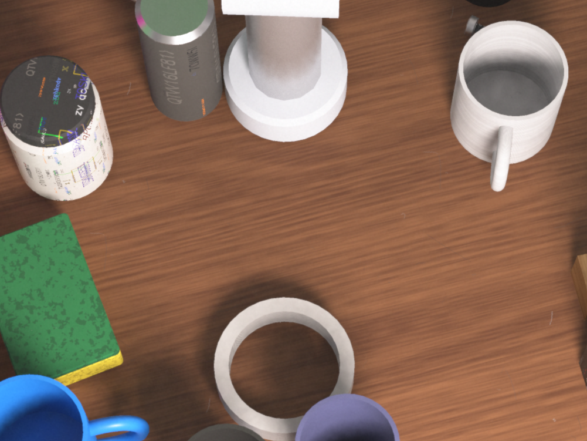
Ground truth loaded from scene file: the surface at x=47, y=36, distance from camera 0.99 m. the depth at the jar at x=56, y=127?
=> Around 0.88 m.
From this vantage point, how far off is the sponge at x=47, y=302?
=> Around 0.91 m.
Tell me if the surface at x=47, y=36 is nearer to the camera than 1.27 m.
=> Yep.
